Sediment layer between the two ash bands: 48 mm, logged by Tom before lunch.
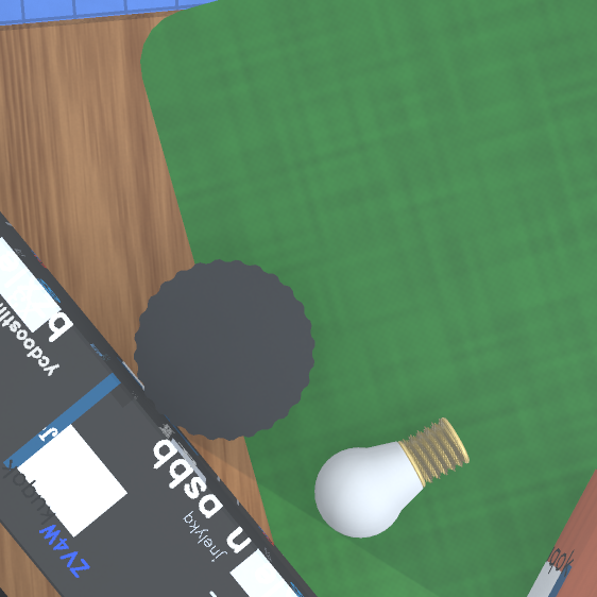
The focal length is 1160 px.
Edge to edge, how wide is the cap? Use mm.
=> 45
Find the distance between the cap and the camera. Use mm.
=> 296
